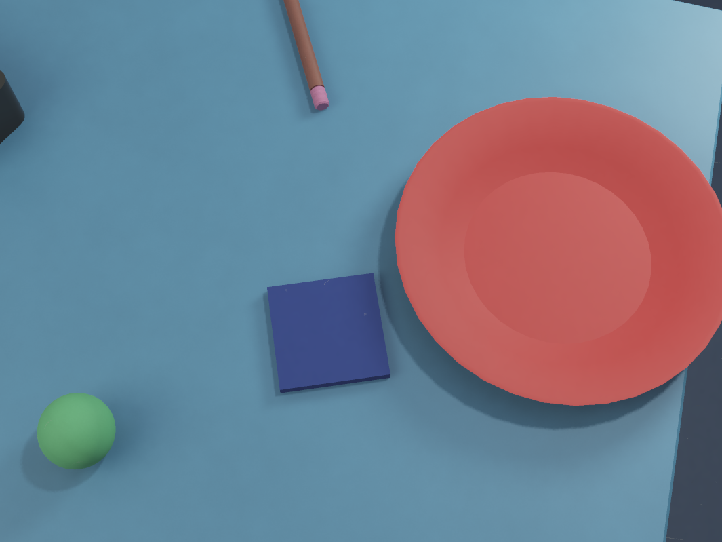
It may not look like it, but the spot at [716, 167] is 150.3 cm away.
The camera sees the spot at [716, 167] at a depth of 150.3 cm.
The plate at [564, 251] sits 65.3 cm from the camera.
